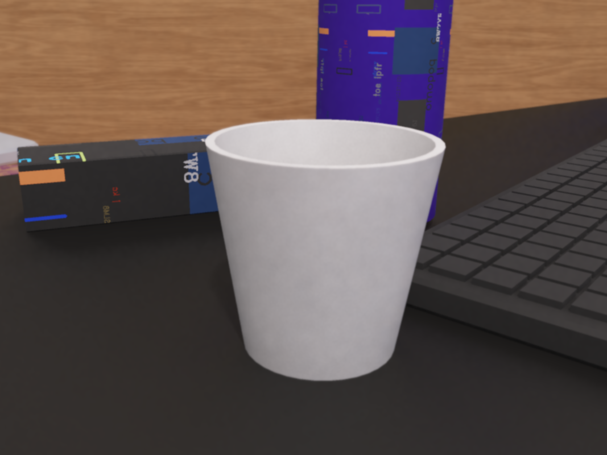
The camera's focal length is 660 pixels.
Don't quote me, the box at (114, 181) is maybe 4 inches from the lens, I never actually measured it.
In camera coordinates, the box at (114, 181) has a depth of 14 inches.
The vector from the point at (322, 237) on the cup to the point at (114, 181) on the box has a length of 8 inches.
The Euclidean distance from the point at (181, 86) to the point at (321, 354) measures 115 inches.
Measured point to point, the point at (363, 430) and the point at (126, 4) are 117 inches apart.
